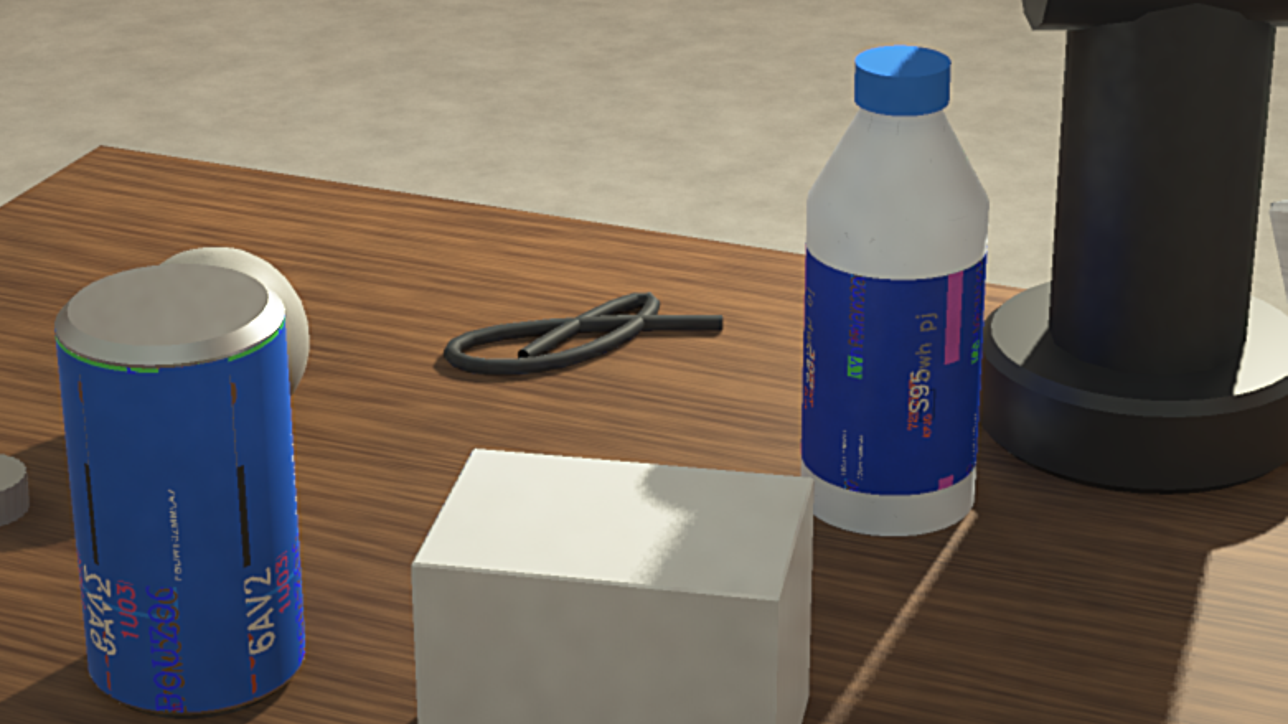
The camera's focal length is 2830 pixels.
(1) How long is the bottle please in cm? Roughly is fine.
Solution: 16 cm
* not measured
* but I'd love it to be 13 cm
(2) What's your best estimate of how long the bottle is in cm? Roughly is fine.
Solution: 16 cm
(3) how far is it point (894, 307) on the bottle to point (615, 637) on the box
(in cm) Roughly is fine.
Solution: 18 cm
